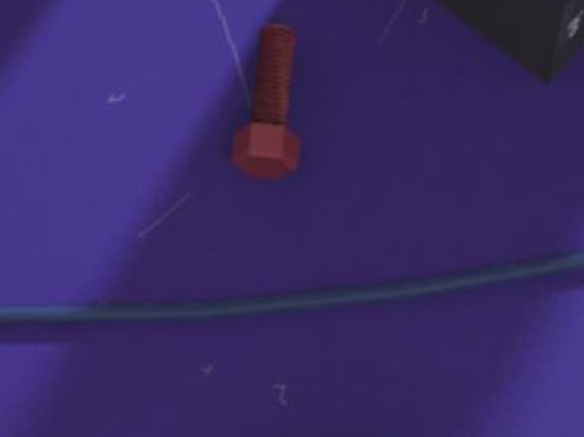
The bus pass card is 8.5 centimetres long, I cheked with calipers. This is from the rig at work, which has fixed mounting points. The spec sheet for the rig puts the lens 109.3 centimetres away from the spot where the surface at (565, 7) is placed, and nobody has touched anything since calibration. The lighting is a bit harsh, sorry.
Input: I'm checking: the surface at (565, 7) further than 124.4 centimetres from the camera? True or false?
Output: False.
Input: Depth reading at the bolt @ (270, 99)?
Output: Roughly 111.5 centimetres.
